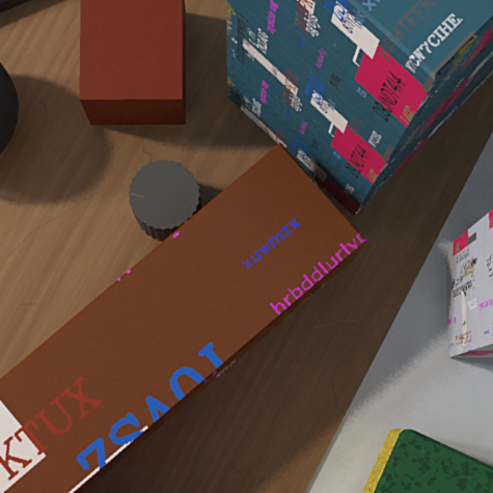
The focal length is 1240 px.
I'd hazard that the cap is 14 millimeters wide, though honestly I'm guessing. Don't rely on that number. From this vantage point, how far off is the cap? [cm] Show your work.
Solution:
Actual size ≈ 2.2 cm
Endpoints: (136, 217), (190, 172)
Size in the image = √((190 - 136)² + (217 - 172)²) = 70 px
Depth = focal length × actual size / size in the image = 1240 × 2.2 / 70 = 39.0 cm
